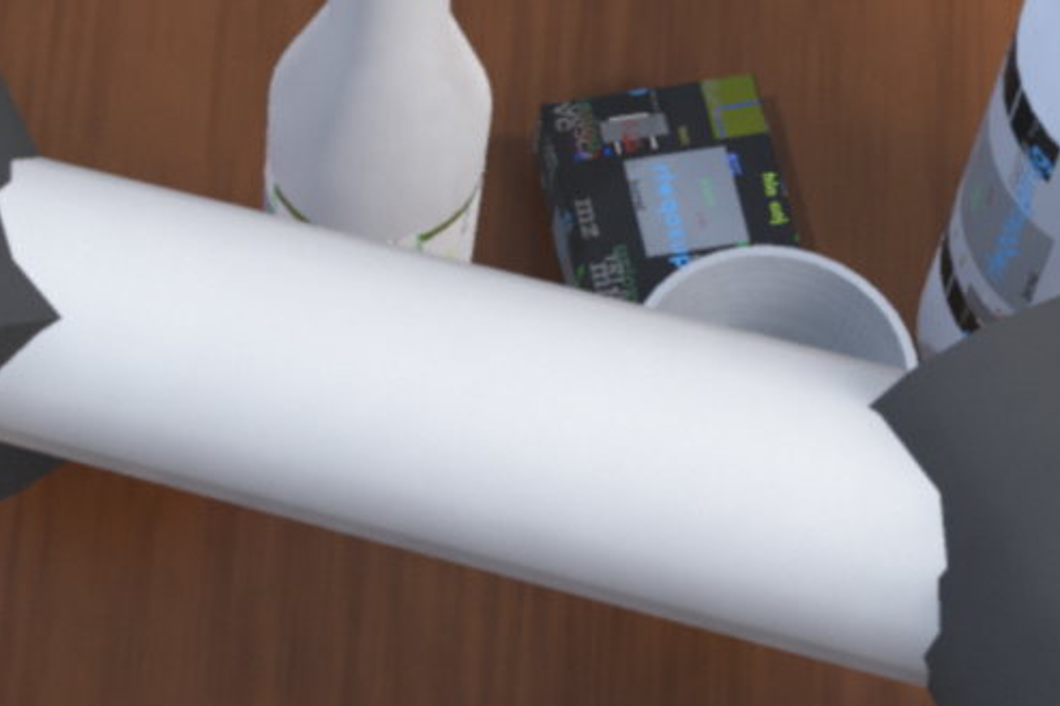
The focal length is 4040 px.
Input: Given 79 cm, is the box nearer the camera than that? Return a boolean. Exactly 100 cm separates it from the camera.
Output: false
